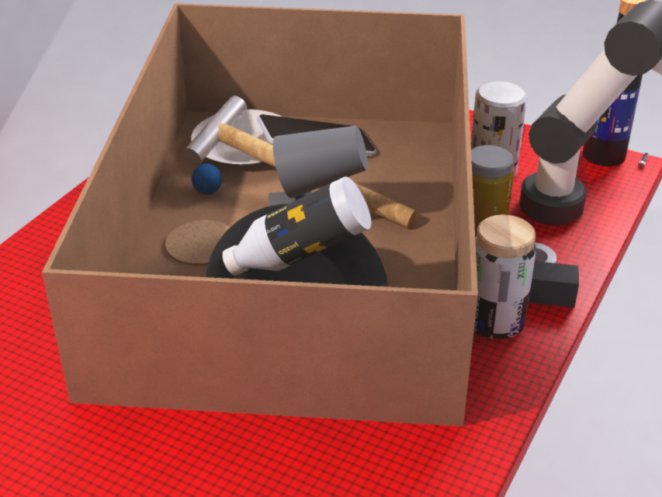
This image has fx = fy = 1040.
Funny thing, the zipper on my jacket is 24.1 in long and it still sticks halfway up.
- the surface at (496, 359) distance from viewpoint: 43.8 in.
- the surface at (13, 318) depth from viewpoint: 45.9 in.
